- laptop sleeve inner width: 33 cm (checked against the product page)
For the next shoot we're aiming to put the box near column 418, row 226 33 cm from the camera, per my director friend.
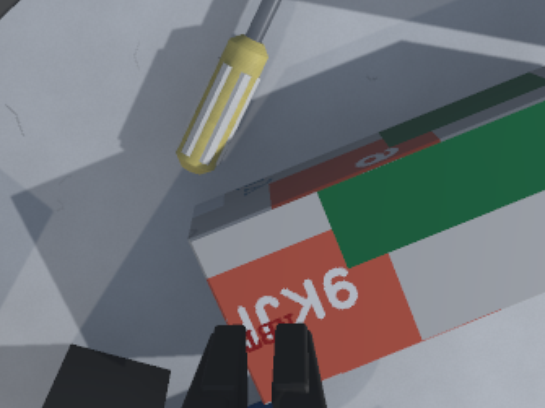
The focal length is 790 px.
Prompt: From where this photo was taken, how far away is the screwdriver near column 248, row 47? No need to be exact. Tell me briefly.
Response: Roughly 24 cm.

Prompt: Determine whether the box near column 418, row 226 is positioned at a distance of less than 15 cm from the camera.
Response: No

